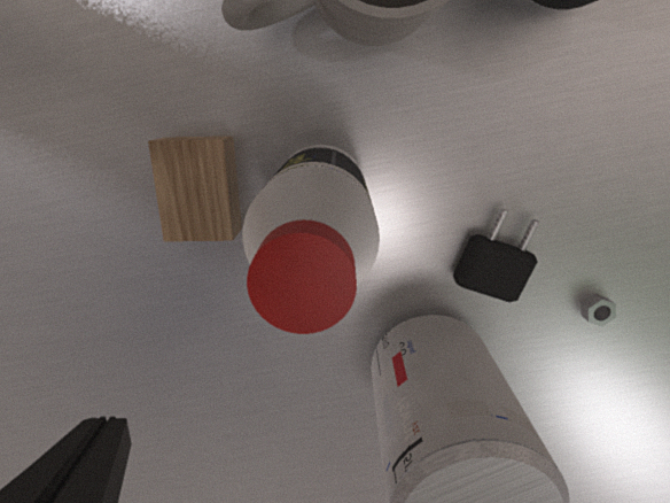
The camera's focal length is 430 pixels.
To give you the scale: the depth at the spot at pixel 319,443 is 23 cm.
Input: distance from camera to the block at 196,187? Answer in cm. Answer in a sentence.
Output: The depth is 16.8 cm.
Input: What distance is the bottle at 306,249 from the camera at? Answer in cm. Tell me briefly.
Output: 8.6 cm.
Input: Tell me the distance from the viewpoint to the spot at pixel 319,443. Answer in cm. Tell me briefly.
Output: Depth: 23 cm.
